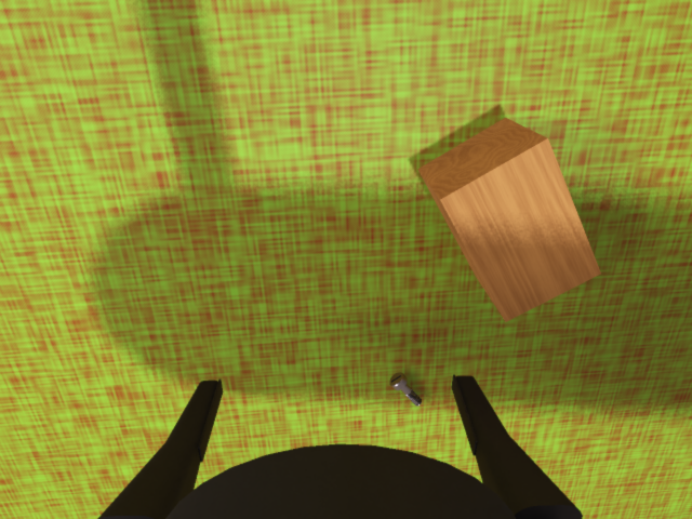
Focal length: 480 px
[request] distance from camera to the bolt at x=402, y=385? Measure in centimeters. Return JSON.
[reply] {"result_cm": 21.2}
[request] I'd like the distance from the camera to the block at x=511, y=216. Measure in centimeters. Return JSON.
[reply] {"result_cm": 15}
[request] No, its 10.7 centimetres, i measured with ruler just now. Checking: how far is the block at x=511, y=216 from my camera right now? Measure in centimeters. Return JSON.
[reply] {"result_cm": 10.7}
